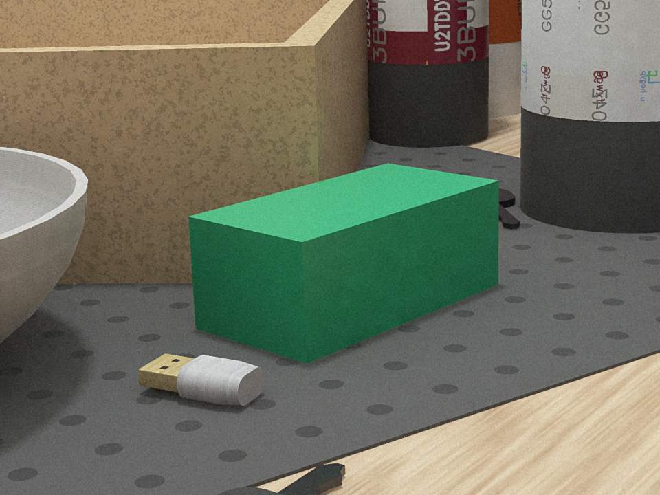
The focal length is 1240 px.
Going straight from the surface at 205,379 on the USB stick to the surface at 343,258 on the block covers 5.4 cm.
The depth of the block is 33 cm.
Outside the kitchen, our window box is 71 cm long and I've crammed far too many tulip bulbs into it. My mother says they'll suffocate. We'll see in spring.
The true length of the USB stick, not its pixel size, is 3.1 cm.
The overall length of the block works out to 9.7 cm.
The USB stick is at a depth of 29.8 cm.
